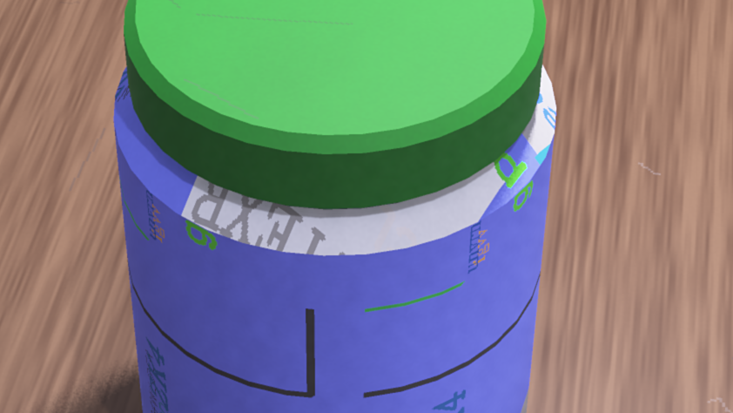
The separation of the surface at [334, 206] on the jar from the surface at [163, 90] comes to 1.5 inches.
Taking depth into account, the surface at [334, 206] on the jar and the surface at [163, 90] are 1.5 inches apart.
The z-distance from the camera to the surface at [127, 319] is 19.1 inches.
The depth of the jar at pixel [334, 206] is 14 inches.
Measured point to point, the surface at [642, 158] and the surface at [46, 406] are 6.9 inches apart.
